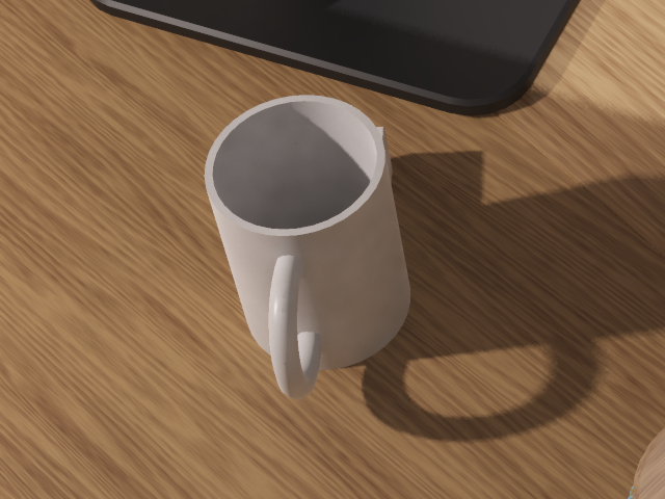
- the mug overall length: 10.6 cm
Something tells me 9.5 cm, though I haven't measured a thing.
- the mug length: 10.6 cm
